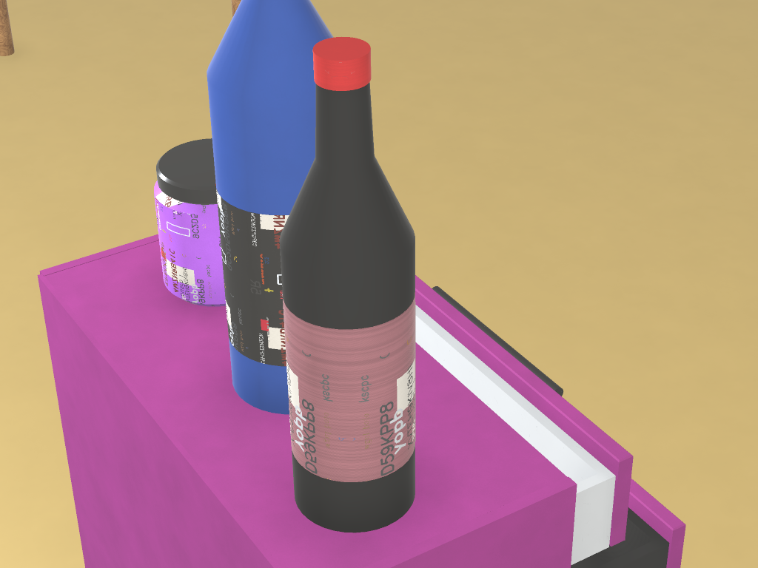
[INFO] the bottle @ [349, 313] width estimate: 7 centimeters
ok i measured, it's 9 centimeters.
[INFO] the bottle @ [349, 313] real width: 9 centimeters
